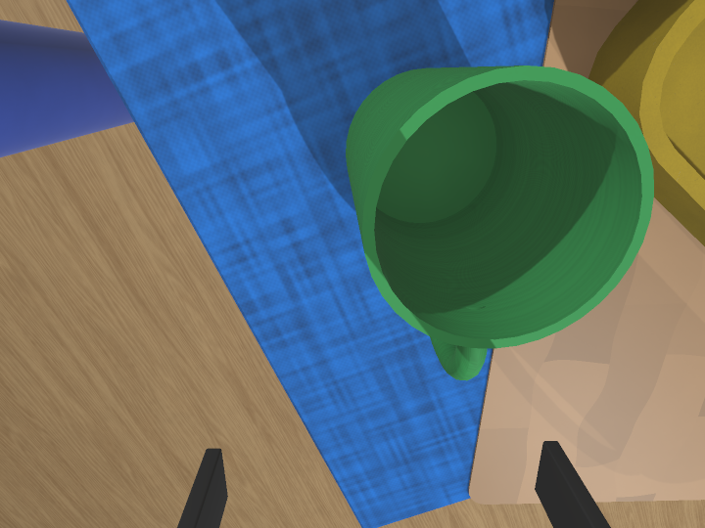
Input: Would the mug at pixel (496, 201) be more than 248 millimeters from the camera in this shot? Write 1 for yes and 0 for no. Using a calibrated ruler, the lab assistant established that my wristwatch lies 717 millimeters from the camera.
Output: 0.
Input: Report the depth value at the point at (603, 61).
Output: 196 millimeters.
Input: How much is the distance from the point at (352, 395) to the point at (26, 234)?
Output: 1080 millimeters.
